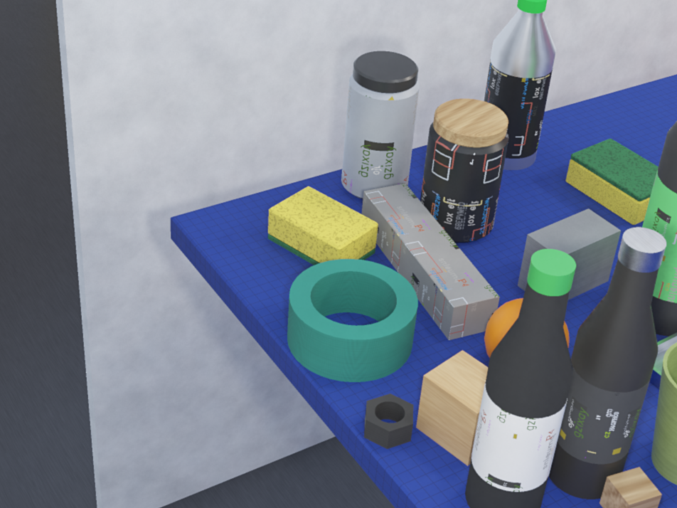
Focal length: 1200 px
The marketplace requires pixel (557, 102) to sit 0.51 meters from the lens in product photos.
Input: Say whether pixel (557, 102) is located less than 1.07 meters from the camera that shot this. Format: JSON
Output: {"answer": false}
